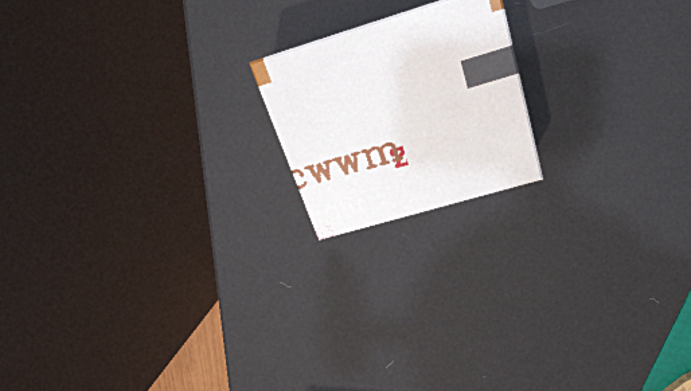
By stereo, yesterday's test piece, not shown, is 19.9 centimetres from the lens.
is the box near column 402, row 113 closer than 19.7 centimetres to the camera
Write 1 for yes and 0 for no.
1
